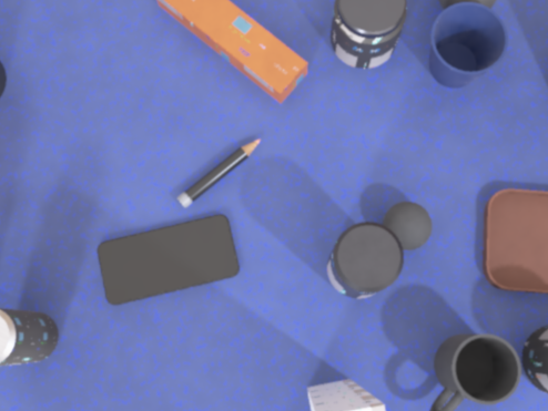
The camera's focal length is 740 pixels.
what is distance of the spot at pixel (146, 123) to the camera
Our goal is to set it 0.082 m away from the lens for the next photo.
About 0.836 m
